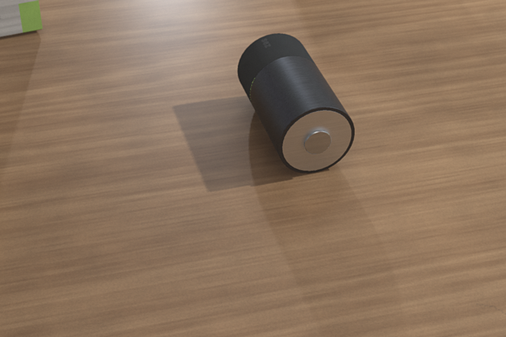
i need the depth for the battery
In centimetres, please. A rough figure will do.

42

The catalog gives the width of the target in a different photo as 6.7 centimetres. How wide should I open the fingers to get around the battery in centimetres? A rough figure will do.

3

